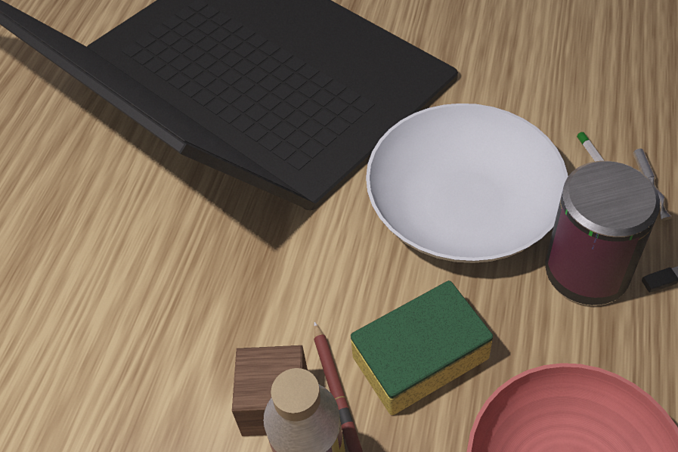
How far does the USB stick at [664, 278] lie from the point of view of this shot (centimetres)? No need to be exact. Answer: 70 cm
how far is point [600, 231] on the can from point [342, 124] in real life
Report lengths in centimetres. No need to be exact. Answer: 30 cm
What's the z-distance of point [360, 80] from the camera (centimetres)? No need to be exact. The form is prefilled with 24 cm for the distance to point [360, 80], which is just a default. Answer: 85 cm
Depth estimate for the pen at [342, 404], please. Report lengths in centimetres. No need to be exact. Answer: 65 cm
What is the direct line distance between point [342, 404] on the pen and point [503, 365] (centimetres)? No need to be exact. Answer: 13 cm
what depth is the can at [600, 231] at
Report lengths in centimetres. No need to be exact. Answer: 61 cm
